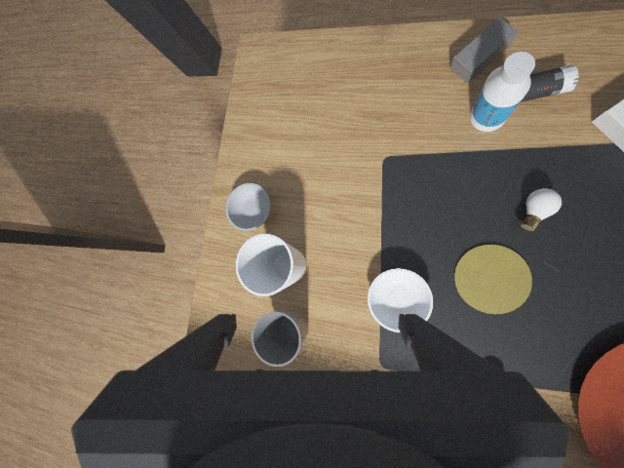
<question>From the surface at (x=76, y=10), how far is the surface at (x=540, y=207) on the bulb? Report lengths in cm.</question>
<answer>About 271.1 centimeters</answer>
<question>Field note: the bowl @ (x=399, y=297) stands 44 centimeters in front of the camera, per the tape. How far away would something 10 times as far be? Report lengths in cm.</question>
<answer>440 centimeters</answer>
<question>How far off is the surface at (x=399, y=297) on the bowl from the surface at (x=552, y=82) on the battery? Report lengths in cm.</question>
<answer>About 34.9 centimeters</answer>
